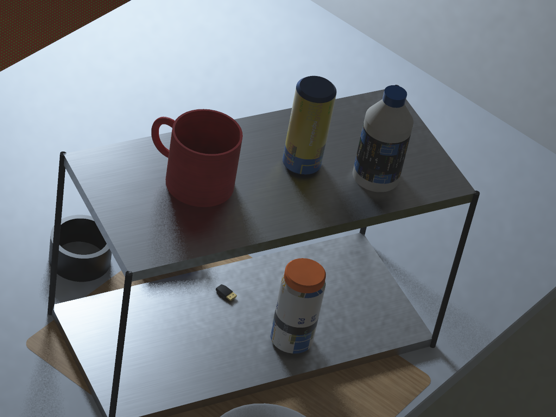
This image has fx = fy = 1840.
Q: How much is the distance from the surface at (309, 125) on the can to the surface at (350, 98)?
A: roughly 0.21 m
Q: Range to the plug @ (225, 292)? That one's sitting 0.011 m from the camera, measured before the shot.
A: It looks closer to 2.66 m, so I'd double-check that 0.011 m.
